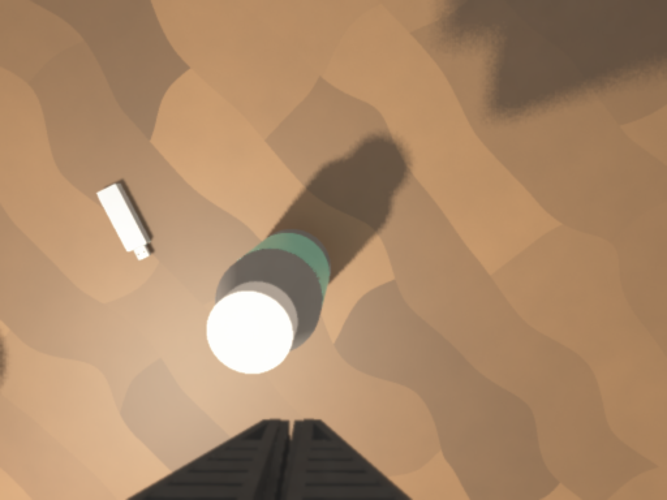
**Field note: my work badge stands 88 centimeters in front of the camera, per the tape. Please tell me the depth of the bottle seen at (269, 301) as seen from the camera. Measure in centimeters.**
14.7 centimeters

